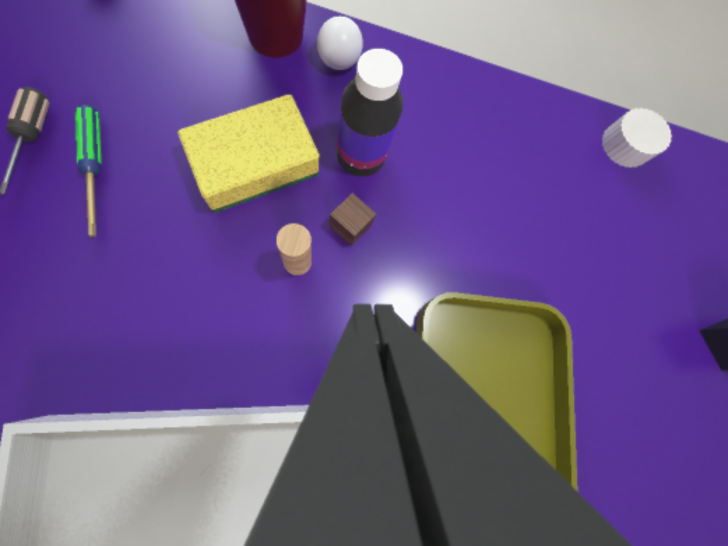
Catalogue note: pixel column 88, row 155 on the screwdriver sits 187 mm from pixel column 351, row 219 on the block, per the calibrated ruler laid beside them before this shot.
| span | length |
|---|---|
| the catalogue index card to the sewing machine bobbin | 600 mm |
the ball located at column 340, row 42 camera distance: 275 mm
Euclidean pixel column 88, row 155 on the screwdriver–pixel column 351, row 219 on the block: 187 mm
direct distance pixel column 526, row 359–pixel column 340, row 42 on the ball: 261 mm
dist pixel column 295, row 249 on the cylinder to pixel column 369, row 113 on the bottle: 90 mm
